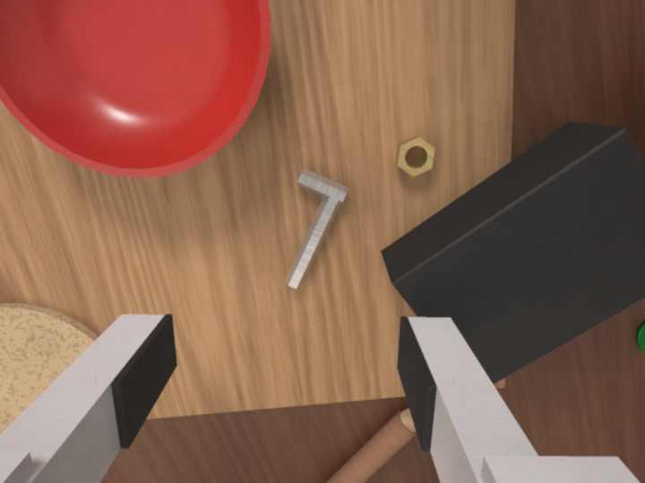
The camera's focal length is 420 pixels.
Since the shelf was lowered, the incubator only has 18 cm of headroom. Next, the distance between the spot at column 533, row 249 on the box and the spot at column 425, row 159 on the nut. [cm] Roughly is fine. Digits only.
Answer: 5
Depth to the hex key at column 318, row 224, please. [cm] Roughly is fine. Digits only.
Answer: 17
